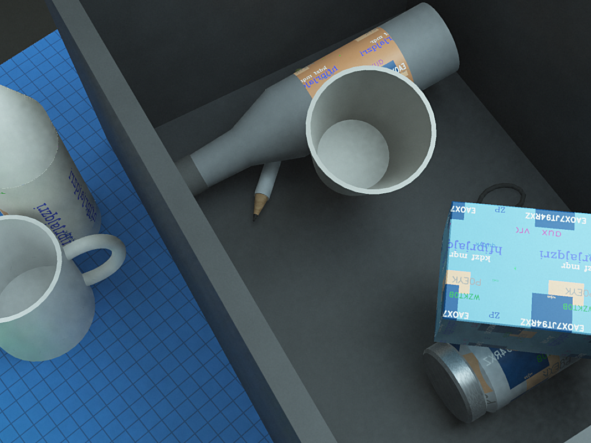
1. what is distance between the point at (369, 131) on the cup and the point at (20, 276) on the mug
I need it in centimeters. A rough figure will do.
28
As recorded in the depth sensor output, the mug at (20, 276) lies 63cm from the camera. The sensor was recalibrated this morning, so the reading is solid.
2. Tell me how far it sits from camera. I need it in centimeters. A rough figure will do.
63
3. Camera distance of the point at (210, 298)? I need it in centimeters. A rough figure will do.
44
